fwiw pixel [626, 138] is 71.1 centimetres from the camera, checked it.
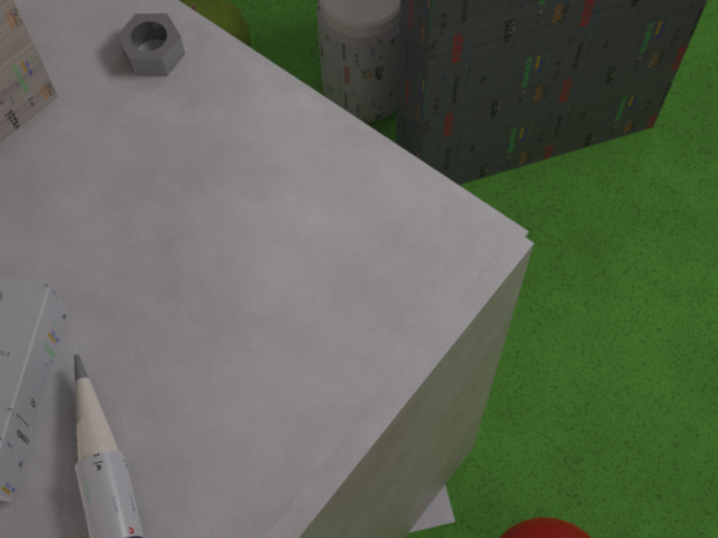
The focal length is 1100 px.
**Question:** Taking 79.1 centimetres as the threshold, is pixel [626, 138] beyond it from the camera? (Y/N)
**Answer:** N

